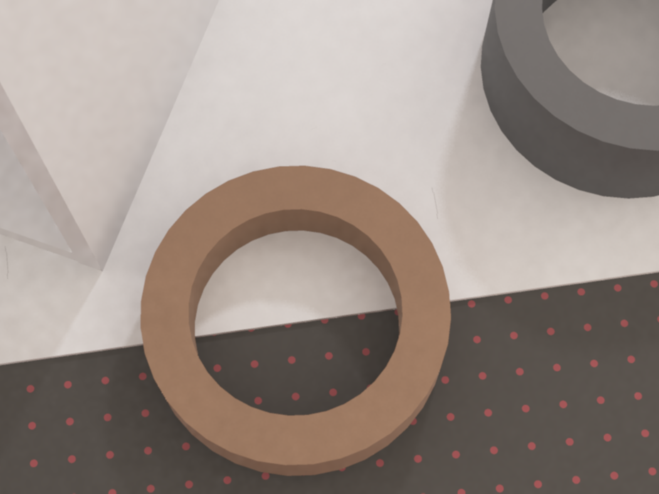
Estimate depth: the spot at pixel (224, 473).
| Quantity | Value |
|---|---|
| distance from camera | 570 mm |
570 mm.
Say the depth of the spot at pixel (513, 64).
565 mm.
